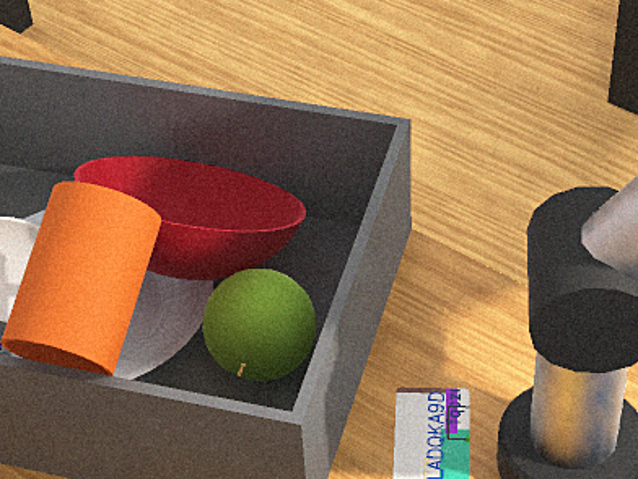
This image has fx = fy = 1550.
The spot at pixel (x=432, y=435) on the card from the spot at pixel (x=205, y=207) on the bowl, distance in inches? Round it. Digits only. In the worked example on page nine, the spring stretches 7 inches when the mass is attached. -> 11
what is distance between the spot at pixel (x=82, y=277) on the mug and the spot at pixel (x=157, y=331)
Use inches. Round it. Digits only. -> 8
